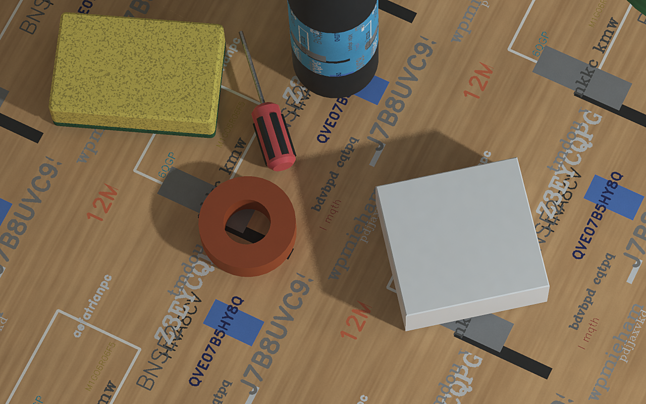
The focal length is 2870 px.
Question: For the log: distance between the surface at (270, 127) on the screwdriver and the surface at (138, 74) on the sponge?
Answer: Approx. 0.1 m

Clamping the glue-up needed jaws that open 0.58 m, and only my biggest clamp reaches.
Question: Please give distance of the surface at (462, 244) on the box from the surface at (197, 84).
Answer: Approx. 0.21 m

